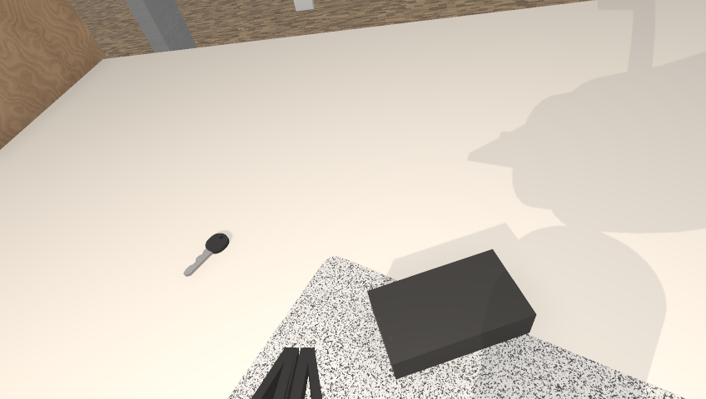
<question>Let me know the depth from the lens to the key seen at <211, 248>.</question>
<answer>0.36 m.</answer>
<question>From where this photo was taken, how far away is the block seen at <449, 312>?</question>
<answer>0.25 m.</answer>
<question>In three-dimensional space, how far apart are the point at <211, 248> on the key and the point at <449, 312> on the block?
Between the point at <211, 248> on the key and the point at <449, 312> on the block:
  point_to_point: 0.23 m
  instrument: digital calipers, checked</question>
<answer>0.23 m.</answer>
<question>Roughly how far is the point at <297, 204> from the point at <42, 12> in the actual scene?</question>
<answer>0.63 m.</answer>
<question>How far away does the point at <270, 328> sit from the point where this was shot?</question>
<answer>0.3 m.</answer>
